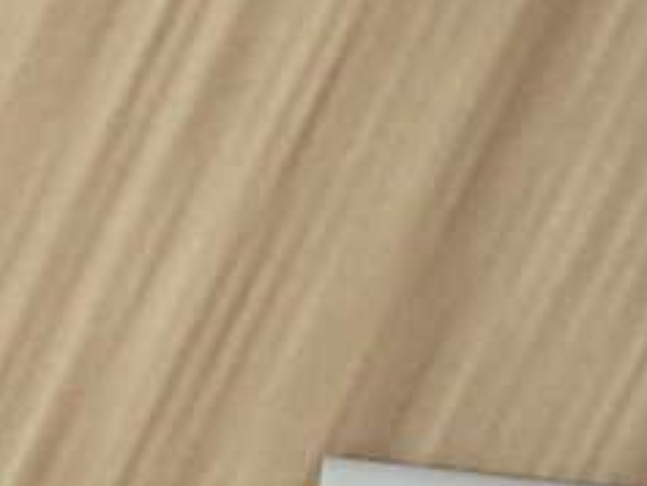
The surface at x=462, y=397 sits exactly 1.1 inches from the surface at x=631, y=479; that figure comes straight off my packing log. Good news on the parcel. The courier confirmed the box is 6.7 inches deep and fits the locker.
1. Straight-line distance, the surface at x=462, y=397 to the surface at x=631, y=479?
1.1 inches.
